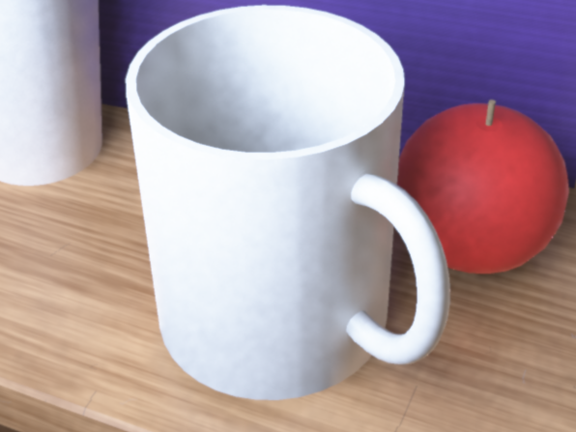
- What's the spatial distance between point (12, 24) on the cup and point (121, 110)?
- Straight-line distance, point (12, 24) on the cup to point (121, 110): 4.4 inches.
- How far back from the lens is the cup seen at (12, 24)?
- The z-distance from the camera to the cup seen at (12, 24) is 15.1 inches.
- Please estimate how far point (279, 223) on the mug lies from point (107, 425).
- As the crow flies, point (279, 223) on the mug to point (107, 425) is 4.2 inches.
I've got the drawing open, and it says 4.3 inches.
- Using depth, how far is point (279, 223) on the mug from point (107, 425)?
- As the crow flies, point (279, 223) on the mug to point (107, 425) is 4.3 inches.
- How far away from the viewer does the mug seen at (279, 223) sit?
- The mug seen at (279, 223) sits 12 inches from the camera.
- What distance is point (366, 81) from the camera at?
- The range from the camera to point (366, 81) is 13.8 inches.
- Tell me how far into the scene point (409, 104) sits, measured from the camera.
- Point (409, 104) sits 17.6 inches from the camera.
